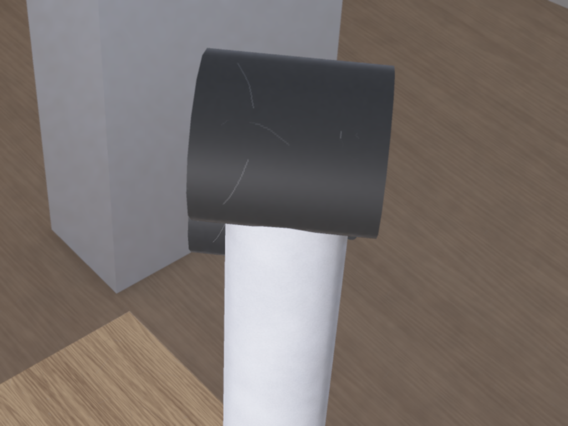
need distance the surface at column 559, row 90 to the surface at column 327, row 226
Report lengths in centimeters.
277
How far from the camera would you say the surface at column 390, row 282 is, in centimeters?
261.2
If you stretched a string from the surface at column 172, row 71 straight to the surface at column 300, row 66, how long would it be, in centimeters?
185.4
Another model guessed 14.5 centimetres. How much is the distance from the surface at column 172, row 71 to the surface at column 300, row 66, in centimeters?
185.4
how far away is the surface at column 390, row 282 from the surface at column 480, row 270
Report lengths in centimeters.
20
